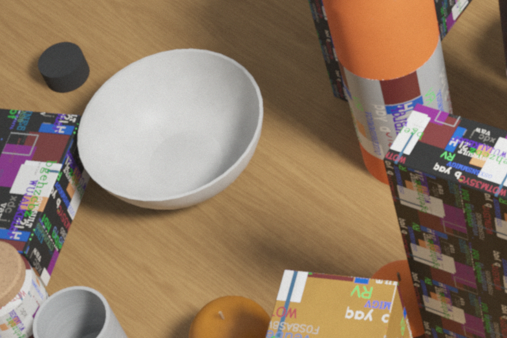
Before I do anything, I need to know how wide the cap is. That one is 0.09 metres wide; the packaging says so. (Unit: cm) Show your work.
Actual size ≈ 9.0 cm, as given
Answer: 9.0 cm
